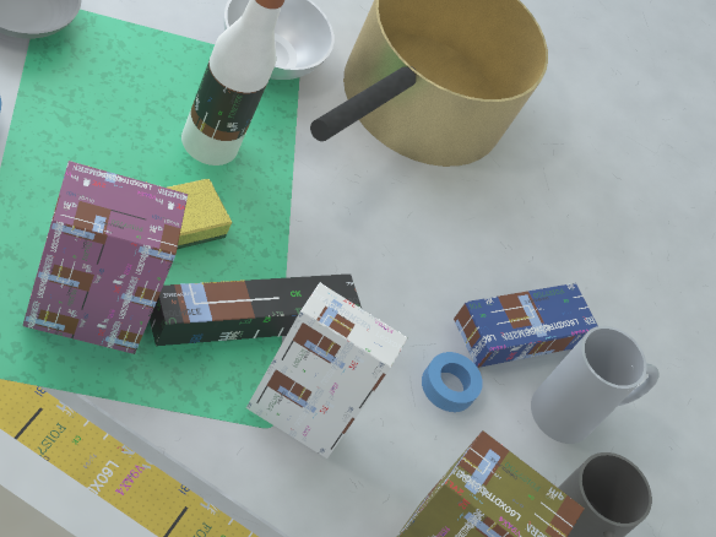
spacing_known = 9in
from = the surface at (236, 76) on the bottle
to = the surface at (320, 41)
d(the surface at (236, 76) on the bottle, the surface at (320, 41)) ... 9in
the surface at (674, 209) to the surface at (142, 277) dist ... 27in
